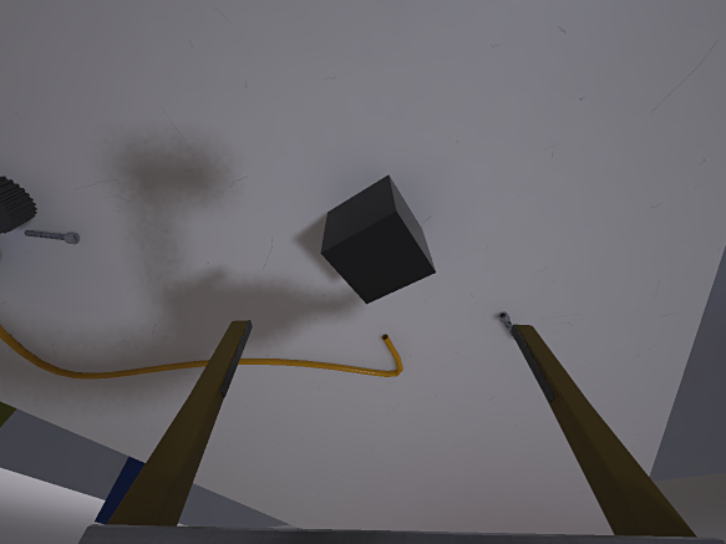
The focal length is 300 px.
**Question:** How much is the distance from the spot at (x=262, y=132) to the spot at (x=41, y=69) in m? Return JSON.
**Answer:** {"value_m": 0.101}

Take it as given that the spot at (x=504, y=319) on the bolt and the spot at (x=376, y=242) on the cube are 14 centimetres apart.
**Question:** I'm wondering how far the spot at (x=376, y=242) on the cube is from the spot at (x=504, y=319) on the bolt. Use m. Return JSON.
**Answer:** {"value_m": 0.14}

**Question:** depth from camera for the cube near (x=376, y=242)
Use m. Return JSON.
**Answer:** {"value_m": 0.141}

